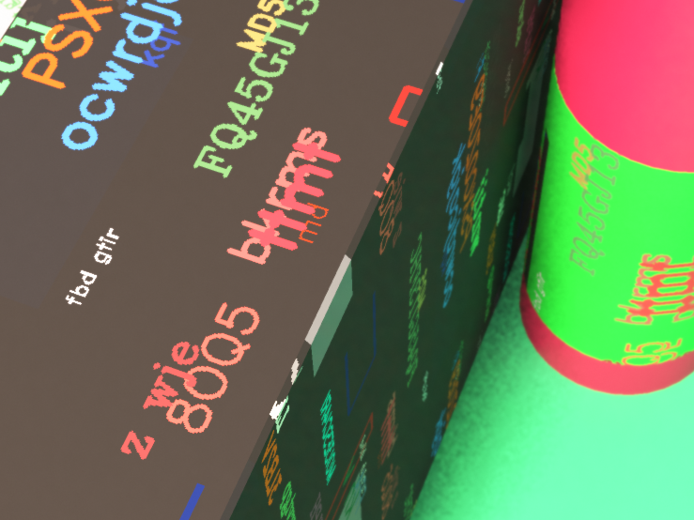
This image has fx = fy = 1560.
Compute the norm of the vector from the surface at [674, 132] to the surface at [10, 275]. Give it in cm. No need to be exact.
12

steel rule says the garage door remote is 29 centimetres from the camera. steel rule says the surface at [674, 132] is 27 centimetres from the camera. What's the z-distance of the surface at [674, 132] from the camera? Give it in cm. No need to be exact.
27

